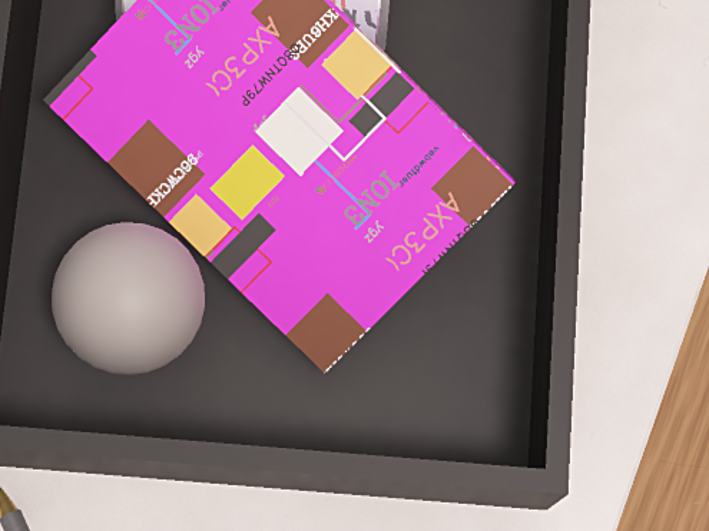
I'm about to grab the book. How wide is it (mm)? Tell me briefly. 119 mm
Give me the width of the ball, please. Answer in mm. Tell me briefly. Looks like 65 mm.
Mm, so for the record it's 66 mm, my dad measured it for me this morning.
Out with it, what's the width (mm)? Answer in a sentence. It's 66 mm, as stated.
